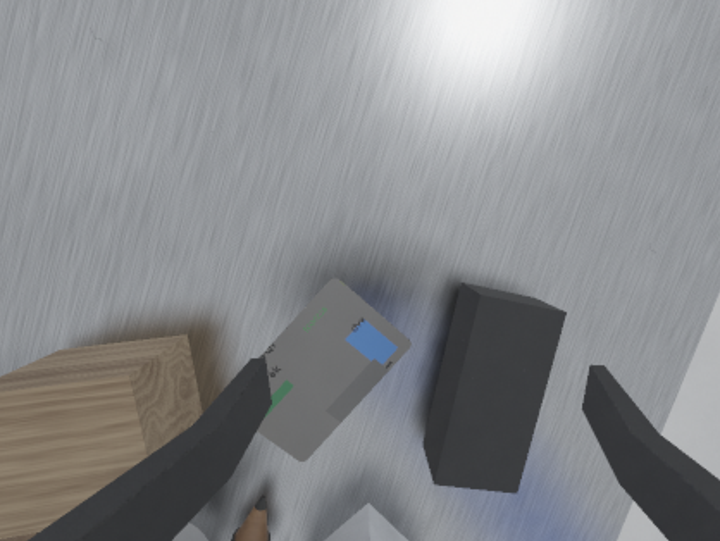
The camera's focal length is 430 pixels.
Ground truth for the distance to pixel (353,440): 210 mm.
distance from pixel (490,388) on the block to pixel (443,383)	28 mm.
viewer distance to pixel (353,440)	210 mm.
